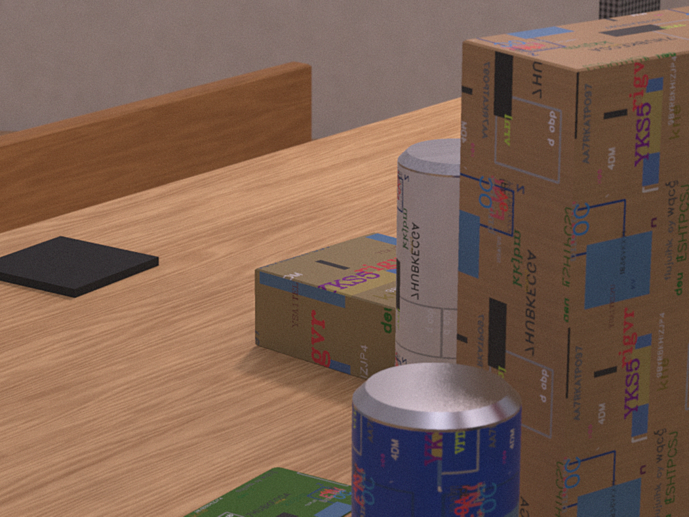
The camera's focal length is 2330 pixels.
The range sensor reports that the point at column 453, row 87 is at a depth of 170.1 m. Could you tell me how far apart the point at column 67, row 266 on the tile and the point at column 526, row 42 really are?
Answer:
Just about 20.3 in.
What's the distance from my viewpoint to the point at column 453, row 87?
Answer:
About 170.1 in, going by the photo. Is 170.1 m a typo?
